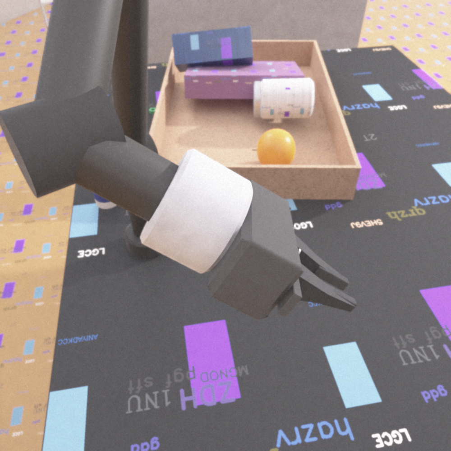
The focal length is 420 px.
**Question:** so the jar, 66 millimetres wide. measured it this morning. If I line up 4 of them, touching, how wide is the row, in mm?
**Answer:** 264 millimetres

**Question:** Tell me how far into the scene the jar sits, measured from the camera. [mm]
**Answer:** ~738 millimetres

